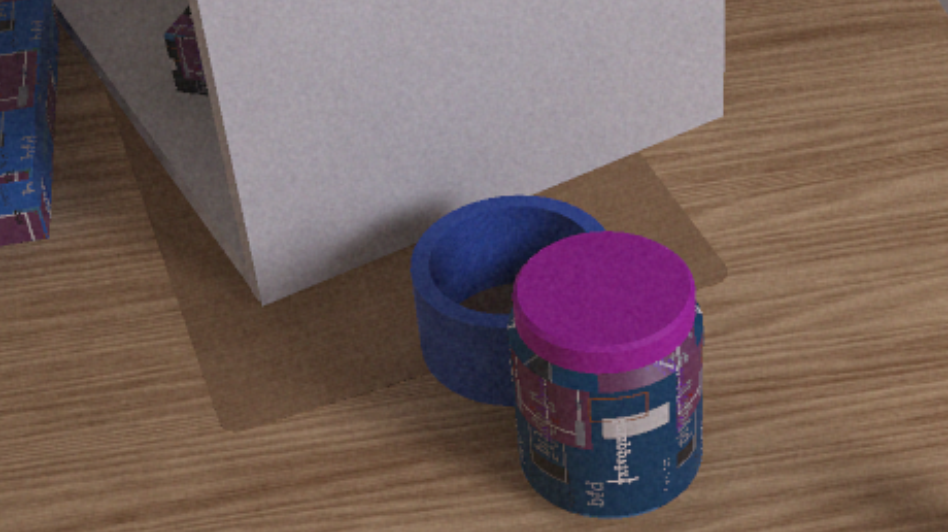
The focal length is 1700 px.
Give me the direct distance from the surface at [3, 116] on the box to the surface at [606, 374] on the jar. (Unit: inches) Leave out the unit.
16.2

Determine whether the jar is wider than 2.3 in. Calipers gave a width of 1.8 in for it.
no

